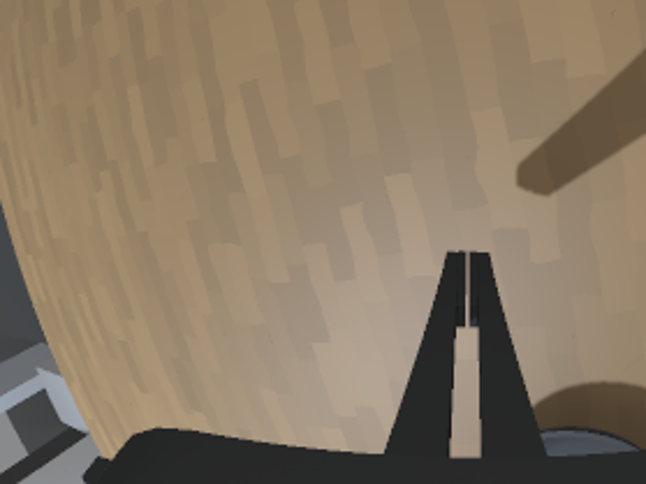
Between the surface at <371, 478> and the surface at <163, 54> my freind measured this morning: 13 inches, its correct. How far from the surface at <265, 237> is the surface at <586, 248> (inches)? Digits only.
7.5
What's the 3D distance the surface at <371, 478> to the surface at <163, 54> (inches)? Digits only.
13
